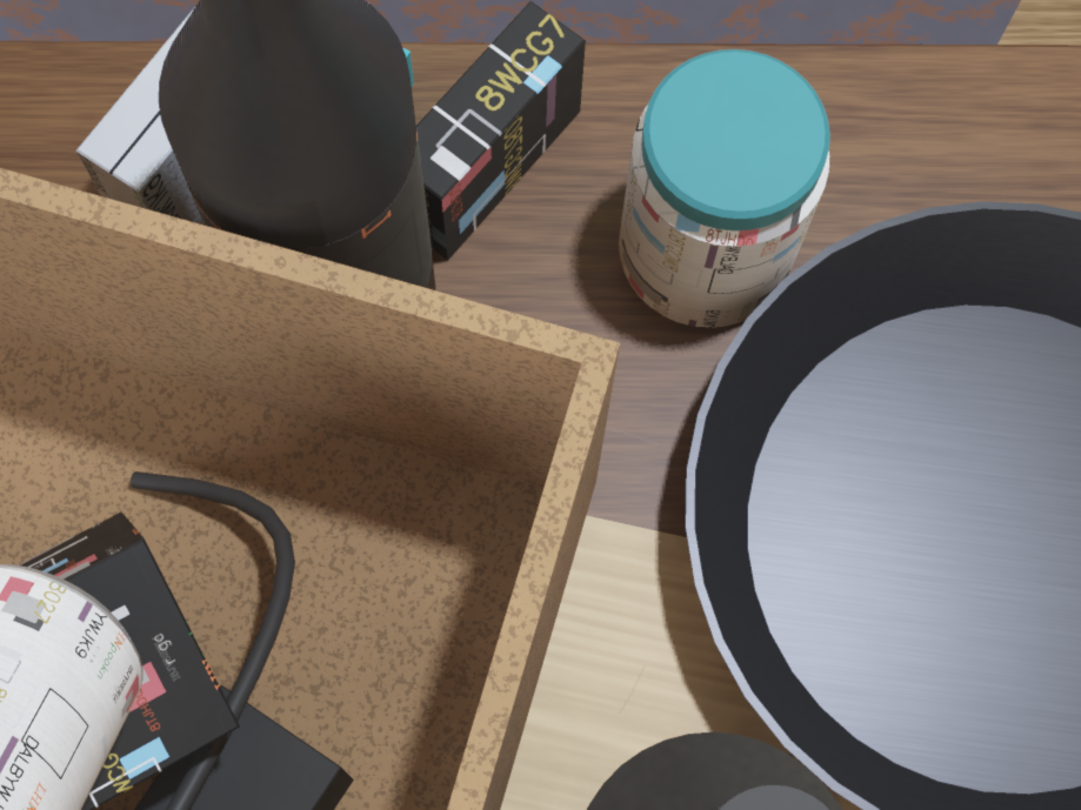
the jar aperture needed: 66 mm
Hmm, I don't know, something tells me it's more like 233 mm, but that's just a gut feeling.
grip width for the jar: 66 mm
